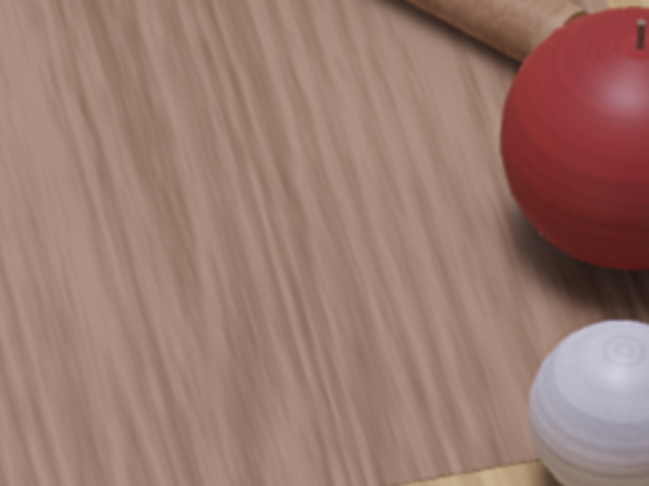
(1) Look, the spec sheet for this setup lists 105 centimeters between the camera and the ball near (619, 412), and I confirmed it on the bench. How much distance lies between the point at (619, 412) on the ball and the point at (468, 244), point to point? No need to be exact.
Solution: Around 11 centimeters
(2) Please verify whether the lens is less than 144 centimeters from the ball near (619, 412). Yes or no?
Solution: Yes
